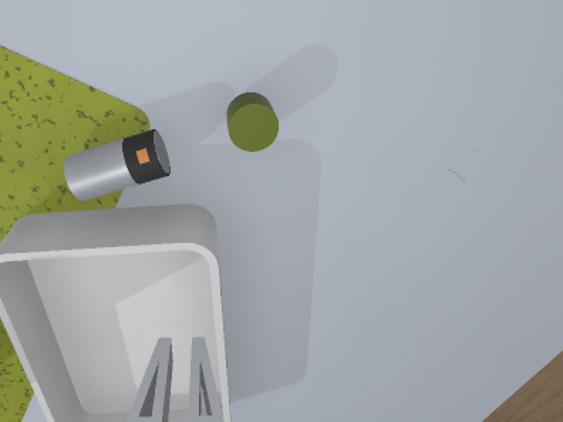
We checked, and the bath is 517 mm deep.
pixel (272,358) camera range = 323 mm
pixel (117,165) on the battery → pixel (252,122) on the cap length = 71 mm
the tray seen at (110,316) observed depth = 269 mm
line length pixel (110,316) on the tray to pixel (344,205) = 177 mm
